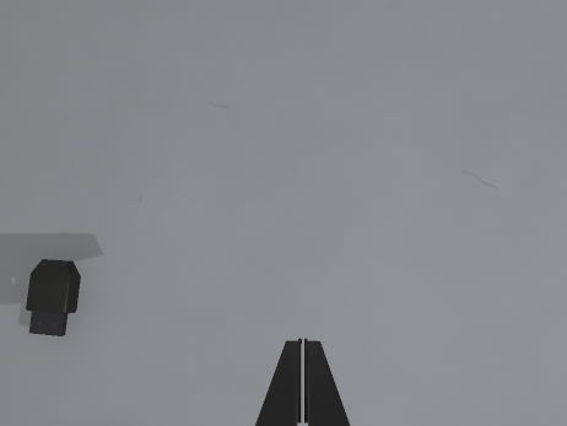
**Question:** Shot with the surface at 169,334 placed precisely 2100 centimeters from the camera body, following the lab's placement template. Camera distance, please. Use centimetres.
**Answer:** About 19.6 centimeters, going by the photo. Is 2100 centimeters a typo?

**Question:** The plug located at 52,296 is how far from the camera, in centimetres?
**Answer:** Approx. 19.6 centimeters.

